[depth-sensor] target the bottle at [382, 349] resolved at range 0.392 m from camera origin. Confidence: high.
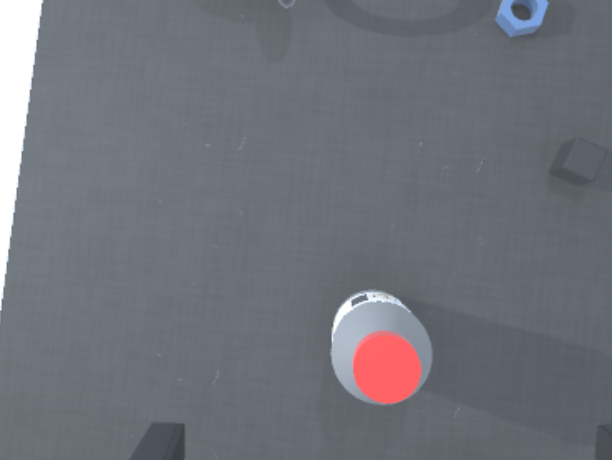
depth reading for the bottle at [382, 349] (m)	0.392
